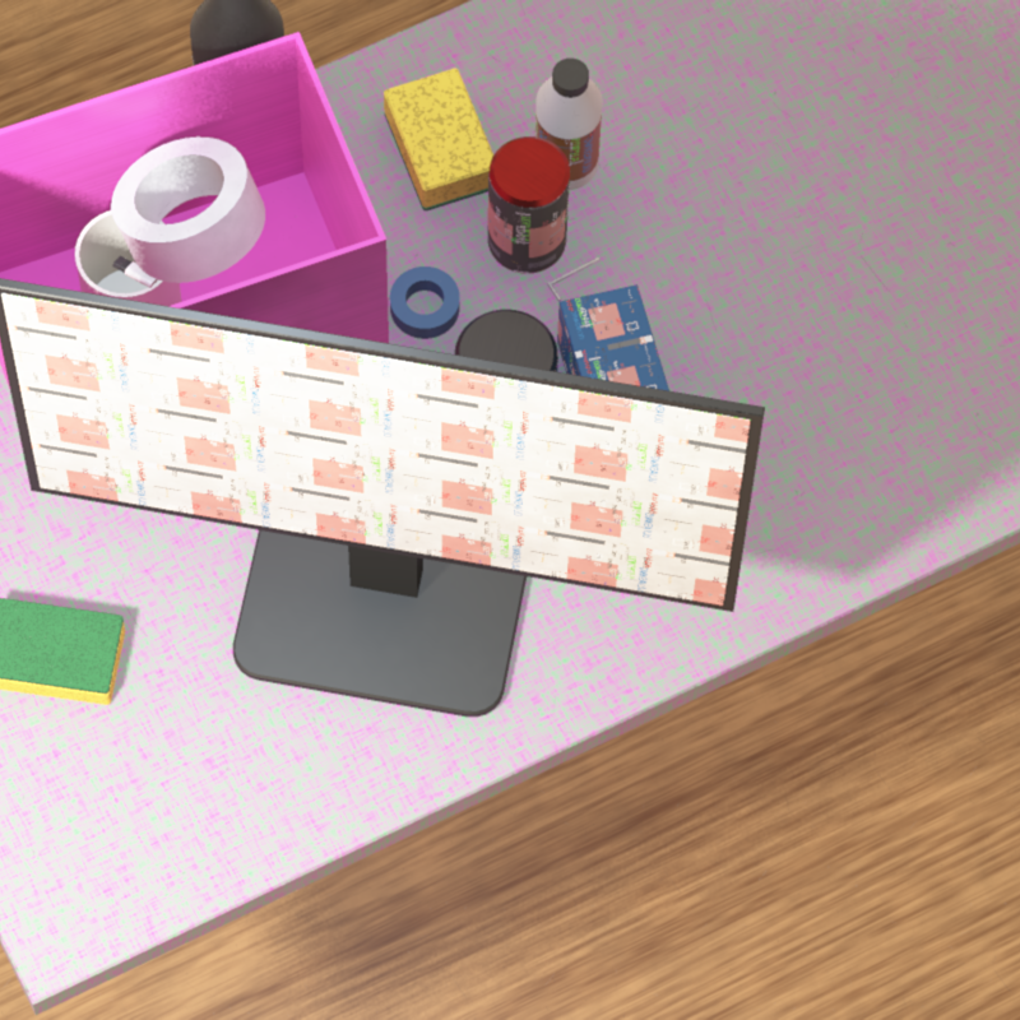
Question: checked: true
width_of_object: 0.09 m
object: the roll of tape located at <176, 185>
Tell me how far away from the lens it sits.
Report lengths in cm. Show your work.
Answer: Physical span = 9.0 cm (from the question)
Endpoints: (125, 241), (252, 178)
Span in pixels = √((252 − 125)² + (241 − 178)²) = 142 px
Focal length ≈ 4290 px
Distance = focal length × physical span ÷ span in pixels = 4290 × 9.0 ÷ 142 = 271.9 cm
